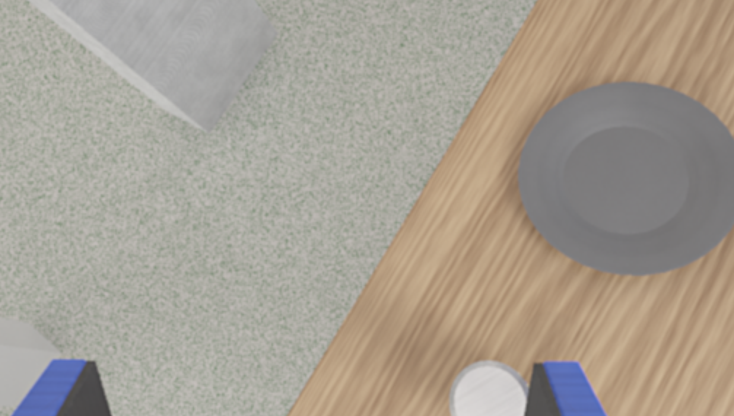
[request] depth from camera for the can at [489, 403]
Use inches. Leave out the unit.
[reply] 14.8
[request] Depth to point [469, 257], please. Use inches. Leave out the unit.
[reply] 21.5
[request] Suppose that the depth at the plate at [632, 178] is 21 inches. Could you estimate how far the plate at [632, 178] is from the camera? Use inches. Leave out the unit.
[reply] 21
